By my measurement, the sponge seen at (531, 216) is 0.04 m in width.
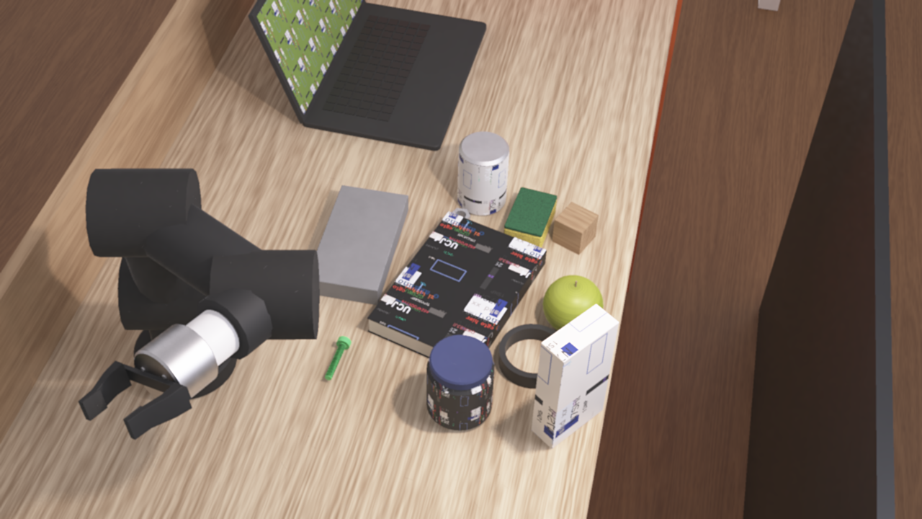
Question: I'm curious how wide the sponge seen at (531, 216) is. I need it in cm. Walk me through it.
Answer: Actual span ≈ 4.0 cm (as stated)
No estimate is needed, so the answer is 4.0 cm.
